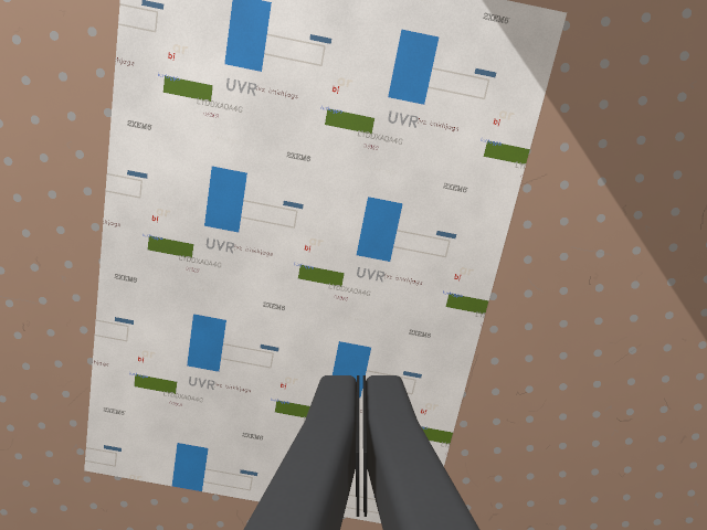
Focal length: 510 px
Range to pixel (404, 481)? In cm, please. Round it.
The depth at pixel (404, 481) is 9 centimetres.

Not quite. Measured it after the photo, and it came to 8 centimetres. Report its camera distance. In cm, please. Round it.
The camera sees pixel (404, 481) at a depth of 8 centimetres.

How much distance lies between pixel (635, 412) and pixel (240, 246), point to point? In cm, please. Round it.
The straight-line distance between pixel (635, 412) and pixel (240, 246) is 22 centimetres.

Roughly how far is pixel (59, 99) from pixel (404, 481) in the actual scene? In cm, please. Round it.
Taking depth into account, pixel (59, 99) and pixel (404, 481) are 23 centimetres apart.

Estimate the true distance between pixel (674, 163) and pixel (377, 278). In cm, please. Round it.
The vector from pixel (674, 163) to pixel (377, 278) has a length of 14 centimetres.

